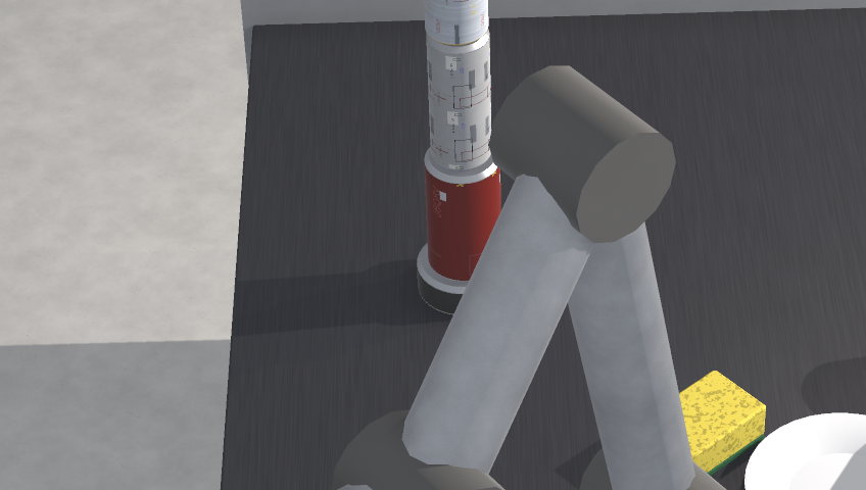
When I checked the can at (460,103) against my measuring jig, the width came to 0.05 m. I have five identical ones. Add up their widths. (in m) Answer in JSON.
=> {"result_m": 0.25}
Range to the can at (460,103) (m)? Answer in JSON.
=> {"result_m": 2.18}
